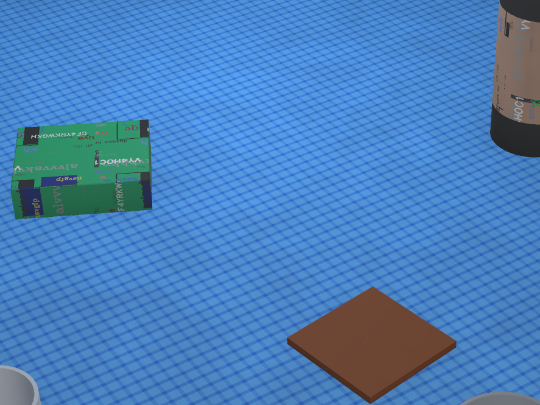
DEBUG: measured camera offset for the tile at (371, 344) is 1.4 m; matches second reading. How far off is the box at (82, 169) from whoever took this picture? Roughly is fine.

around 1.6 m

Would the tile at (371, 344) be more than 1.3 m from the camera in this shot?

yes

